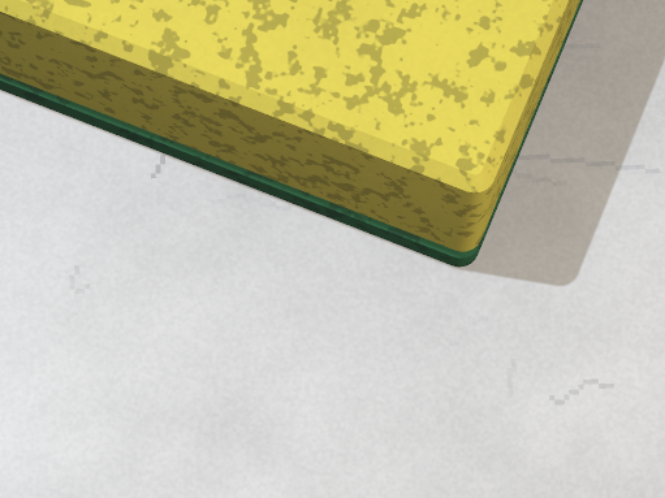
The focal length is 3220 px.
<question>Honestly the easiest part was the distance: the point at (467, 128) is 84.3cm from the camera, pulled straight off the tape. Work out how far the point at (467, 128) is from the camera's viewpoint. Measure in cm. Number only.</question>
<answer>84.3</answer>
